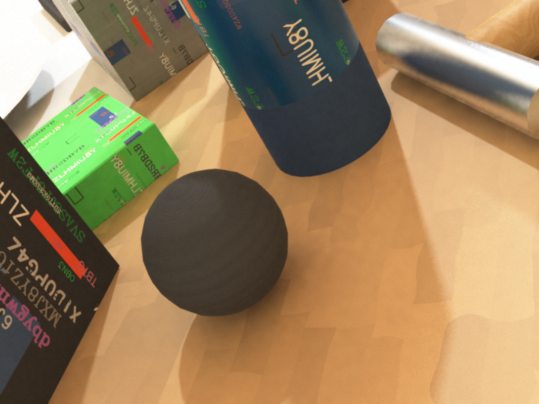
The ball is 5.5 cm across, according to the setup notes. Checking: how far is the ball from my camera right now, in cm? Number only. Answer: 28.1
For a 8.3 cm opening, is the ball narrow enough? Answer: yes
